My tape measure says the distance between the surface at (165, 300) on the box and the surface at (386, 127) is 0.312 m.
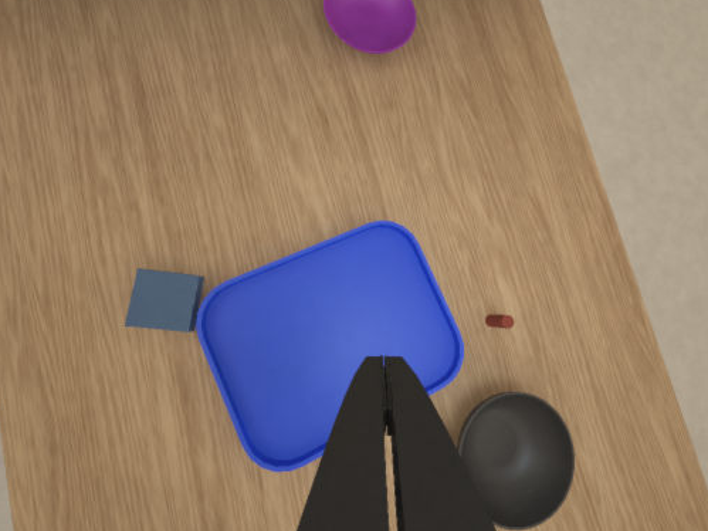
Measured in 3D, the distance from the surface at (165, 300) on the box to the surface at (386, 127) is 0.312 m.
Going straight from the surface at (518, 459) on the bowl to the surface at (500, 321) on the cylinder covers 0.159 m.
